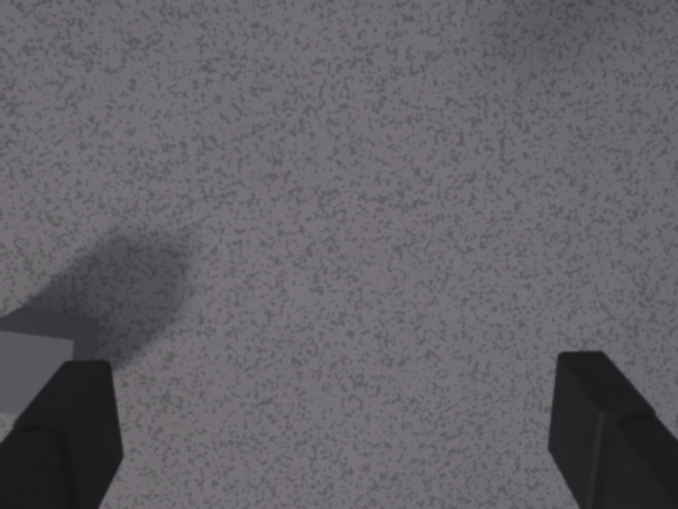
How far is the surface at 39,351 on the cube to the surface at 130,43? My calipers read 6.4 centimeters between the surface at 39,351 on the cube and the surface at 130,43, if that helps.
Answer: 6.4 centimeters.
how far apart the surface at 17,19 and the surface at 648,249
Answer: Approx. 14.5 centimeters.
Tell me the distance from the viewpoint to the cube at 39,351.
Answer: Approx. 12 centimeters.
